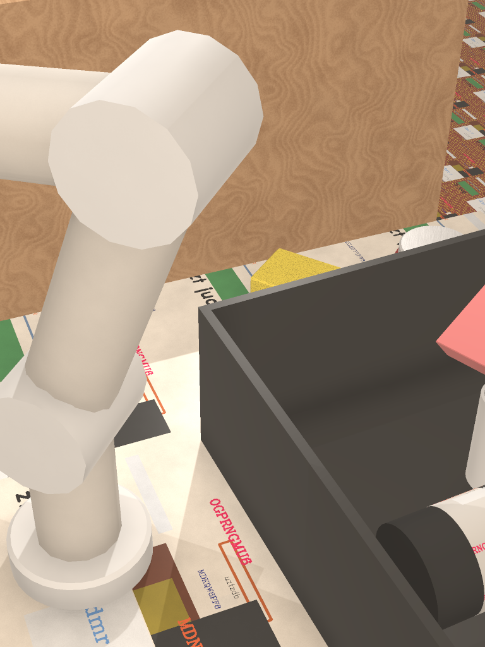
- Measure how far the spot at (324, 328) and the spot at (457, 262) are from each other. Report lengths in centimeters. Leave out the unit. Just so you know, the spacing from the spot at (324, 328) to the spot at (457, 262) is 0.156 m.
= 15.6
